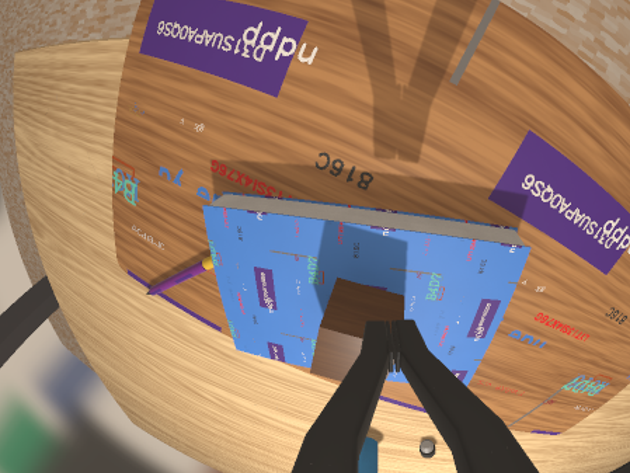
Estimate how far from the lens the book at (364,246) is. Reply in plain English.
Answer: The camera depth at the book at (364,246) is 17 cm.
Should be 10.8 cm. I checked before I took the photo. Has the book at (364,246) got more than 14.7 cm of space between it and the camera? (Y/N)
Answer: N
